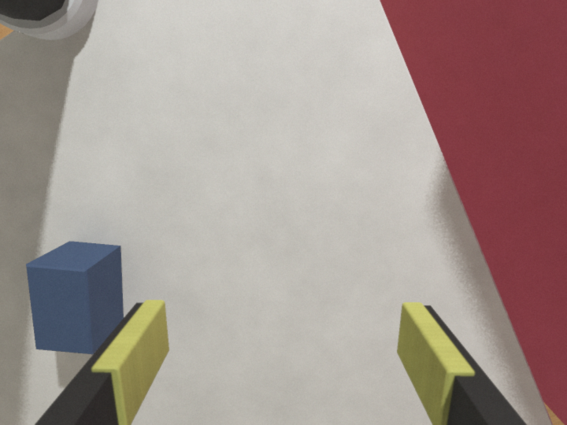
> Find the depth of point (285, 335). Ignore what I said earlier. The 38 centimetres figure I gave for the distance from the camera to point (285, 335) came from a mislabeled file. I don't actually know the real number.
About 32.6 centimetres
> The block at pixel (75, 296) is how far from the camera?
About 25.8 centimetres
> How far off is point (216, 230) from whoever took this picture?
About 29.9 centimetres
